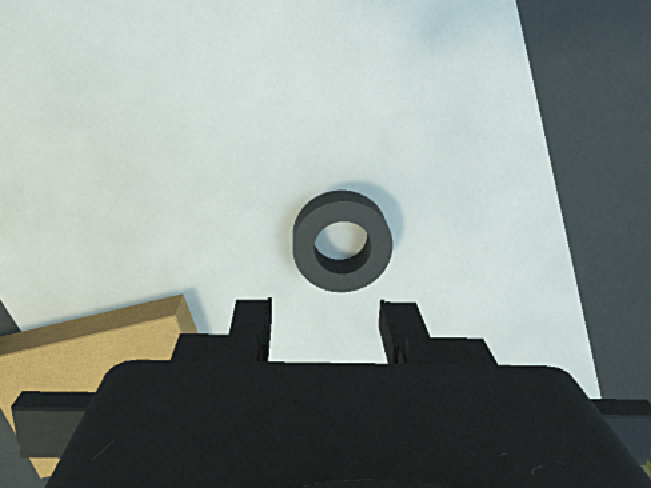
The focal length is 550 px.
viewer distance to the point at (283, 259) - 33 centimeters.
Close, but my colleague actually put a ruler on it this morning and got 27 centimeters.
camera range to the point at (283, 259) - 27 centimeters.
